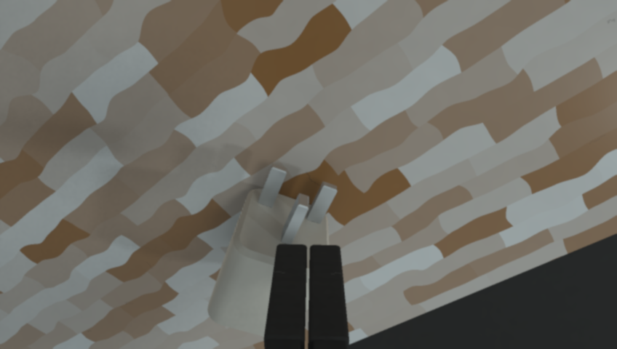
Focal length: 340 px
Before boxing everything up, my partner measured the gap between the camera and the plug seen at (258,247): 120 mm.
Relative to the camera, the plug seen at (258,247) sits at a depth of 120 mm.
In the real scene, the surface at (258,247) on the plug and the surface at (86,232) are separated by 104 mm, point to point.
